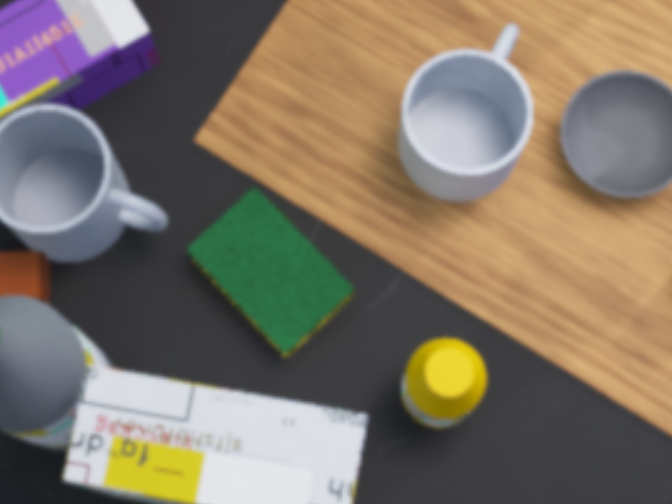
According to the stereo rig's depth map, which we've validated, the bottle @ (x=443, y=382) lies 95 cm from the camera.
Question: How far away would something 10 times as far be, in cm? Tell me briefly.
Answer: That would be 950 cm.

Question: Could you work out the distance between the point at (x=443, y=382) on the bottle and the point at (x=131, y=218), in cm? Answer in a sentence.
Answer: The direct distance between the point at (x=443, y=382) on the bottle and the point at (x=131, y=218) works out to 25.2 cm.

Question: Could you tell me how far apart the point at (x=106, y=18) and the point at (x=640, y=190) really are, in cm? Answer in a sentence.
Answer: The Euclidean distance from the point at (x=106, y=18) to the point at (x=640, y=190) measures 38.4 cm.

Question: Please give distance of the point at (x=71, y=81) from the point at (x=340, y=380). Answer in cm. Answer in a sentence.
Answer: The straight-line distance between the point at (x=71, y=81) and the point at (x=340, y=380) is 27.6 cm.

